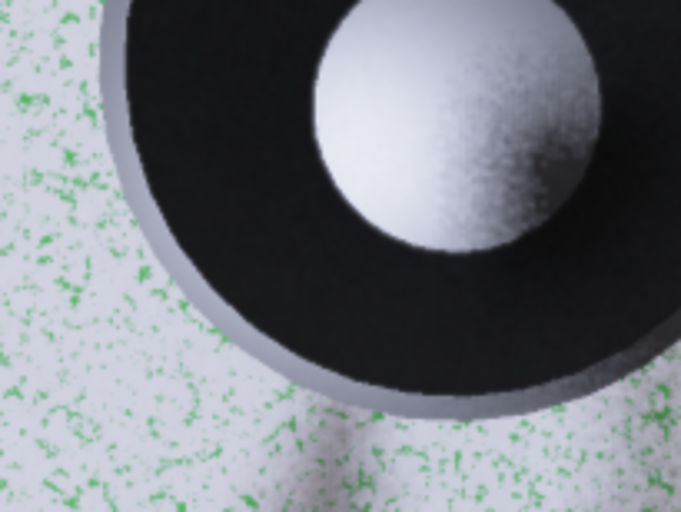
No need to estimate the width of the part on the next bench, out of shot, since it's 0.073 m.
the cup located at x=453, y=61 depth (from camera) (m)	0.29
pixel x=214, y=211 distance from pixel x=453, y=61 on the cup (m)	0.09
